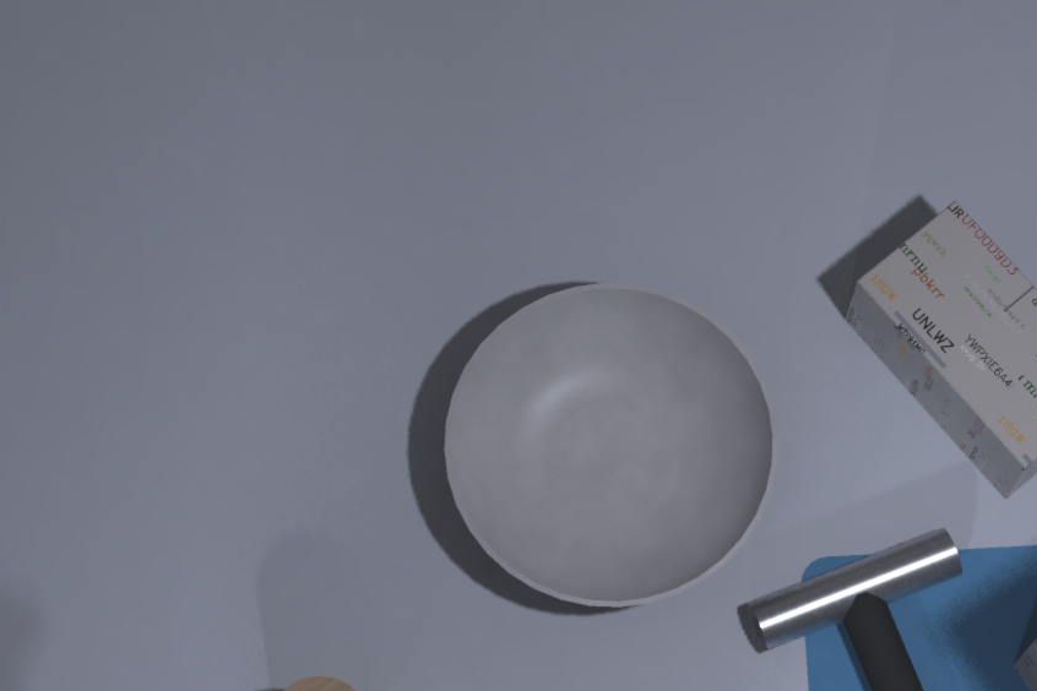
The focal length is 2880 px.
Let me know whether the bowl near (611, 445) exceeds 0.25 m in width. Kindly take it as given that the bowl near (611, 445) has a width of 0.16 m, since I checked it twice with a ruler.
no
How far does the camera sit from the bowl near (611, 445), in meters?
1.42
